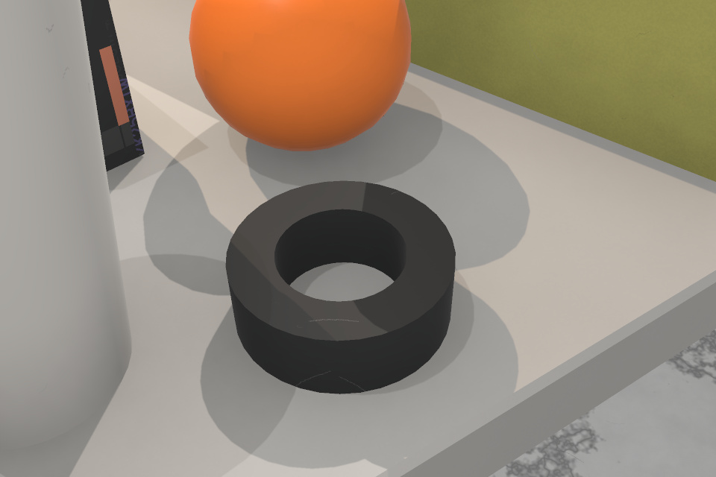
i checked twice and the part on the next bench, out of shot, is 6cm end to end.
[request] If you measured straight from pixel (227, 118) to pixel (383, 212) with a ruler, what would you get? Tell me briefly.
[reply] Approximately 6cm.
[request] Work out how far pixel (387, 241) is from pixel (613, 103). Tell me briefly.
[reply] Looks like 9cm.
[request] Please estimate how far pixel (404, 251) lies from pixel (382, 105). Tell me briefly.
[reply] Close to 6cm.
